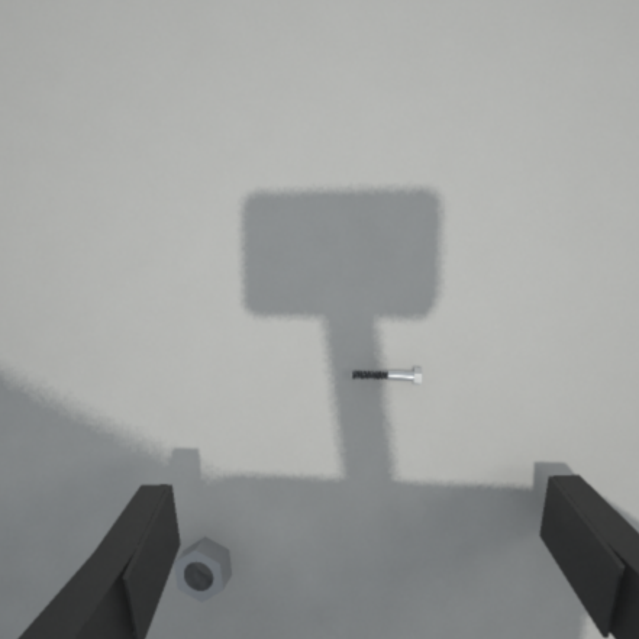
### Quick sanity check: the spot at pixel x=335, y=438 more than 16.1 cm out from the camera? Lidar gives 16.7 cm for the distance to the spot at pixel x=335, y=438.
Yes

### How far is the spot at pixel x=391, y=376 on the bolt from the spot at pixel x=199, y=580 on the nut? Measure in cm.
10.8

